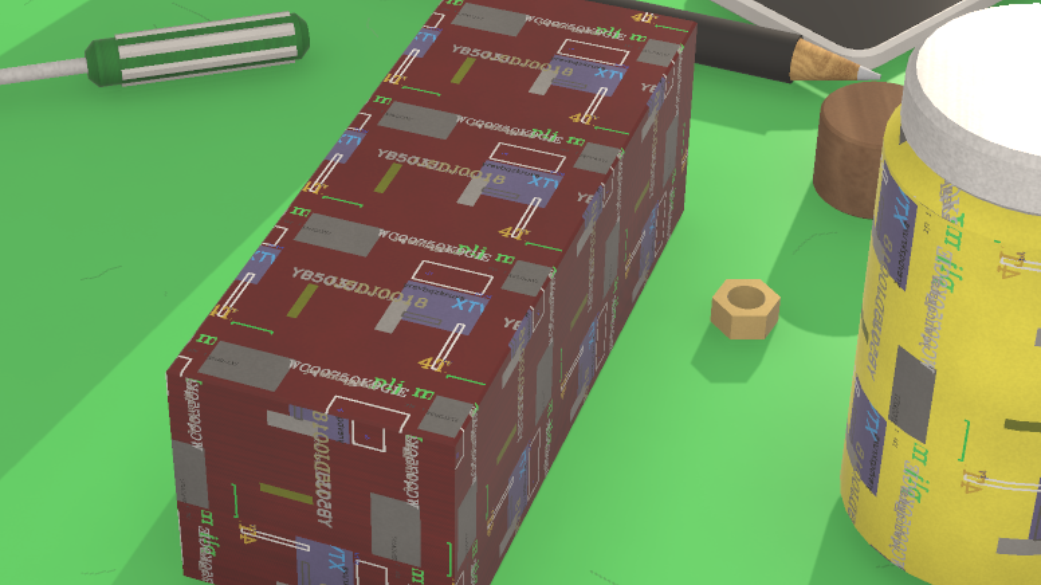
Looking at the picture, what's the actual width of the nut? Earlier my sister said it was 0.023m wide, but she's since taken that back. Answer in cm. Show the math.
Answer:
Distance ≈ 64.9 cm
Endpoints: (711, 309), (778, 309)
Size in pixels = 778 − 711 = 67 px
Focal length ≈ 2410 px
True size = distance × size in pixels ÷ focal length = 64.9 × 67 ÷ 2410 = 1.8 cm
